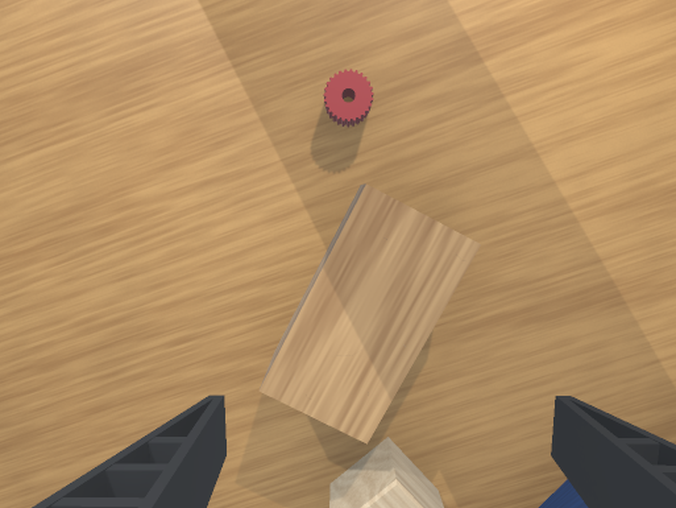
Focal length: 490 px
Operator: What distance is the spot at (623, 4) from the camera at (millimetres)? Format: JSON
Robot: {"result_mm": 221}
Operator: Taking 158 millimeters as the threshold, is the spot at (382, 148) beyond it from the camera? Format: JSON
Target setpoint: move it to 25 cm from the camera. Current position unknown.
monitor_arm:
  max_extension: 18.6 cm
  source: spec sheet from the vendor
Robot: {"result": true}
